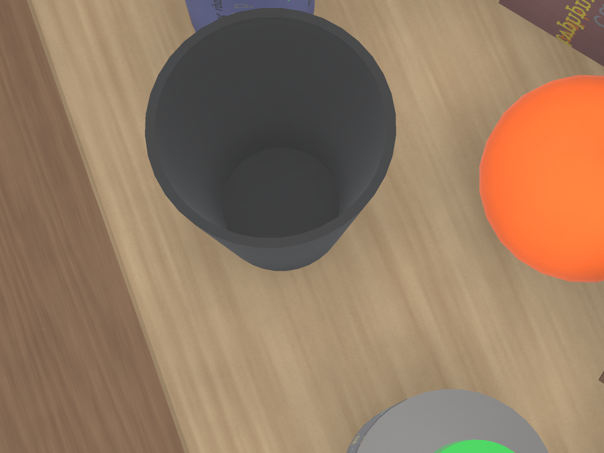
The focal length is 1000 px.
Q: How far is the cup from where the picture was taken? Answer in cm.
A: 39.3 centimeters.
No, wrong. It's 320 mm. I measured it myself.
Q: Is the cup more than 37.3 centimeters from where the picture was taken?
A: No.
